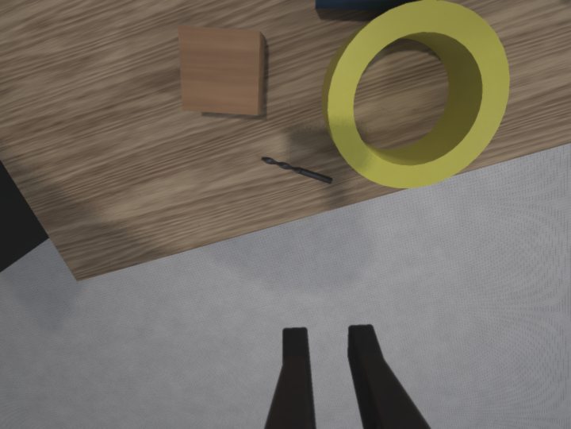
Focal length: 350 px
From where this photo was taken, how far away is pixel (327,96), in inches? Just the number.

8.5

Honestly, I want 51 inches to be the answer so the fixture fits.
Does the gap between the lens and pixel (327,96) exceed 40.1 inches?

No

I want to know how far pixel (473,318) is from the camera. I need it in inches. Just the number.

50.2

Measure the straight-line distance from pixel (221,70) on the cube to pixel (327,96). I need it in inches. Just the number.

2.6

